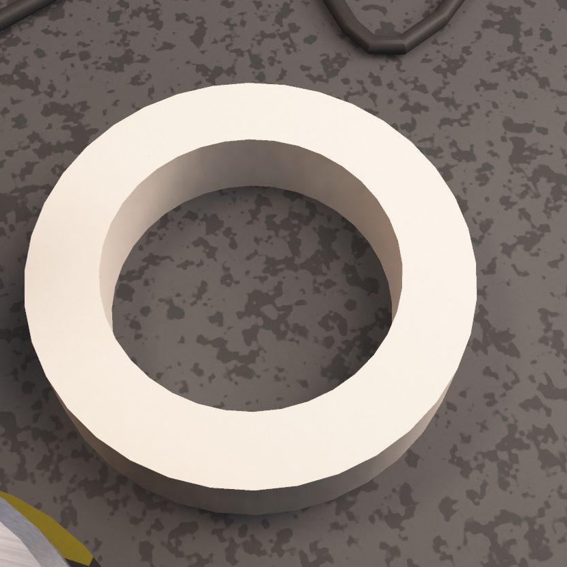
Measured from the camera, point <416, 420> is 241 mm away.
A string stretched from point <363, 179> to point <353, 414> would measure 64 mm.
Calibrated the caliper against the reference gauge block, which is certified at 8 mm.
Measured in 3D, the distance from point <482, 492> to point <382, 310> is 54 mm.
